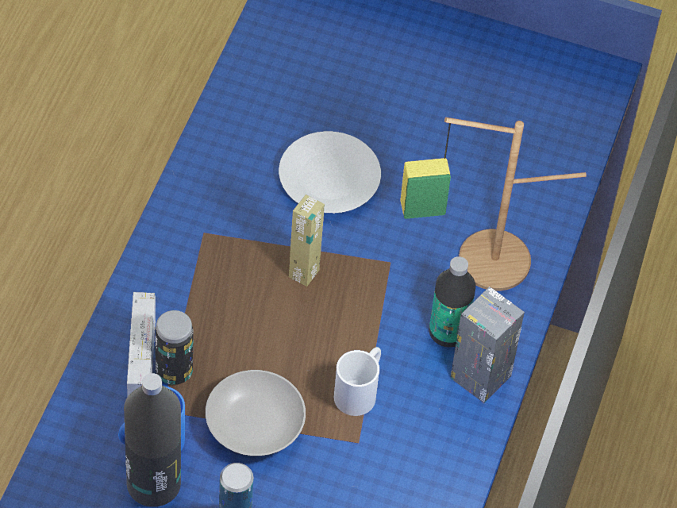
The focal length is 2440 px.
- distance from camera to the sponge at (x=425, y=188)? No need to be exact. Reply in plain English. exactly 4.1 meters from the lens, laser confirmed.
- The distance from the camera to the sponge at (x=425, y=188) is 4.1 meters.
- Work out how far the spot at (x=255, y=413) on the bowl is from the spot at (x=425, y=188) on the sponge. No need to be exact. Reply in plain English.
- A string stretched from the spot at (x=255, y=413) on the bowl to the spot at (x=425, y=188) on the sponge would measure 0.5 meters.
